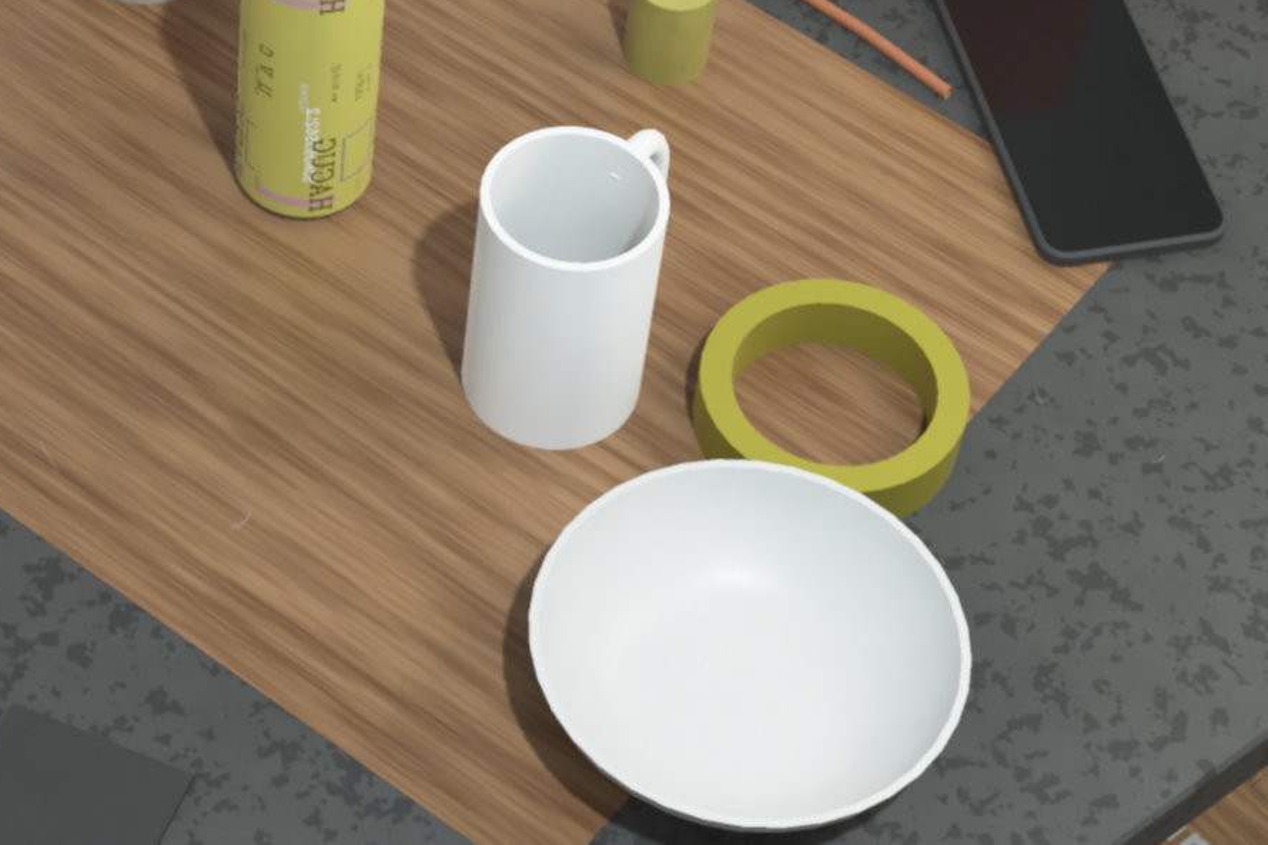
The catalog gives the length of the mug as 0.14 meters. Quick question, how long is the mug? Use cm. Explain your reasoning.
Actual size ≈ 14.0 cm, as given
Answer: 14.0 cm
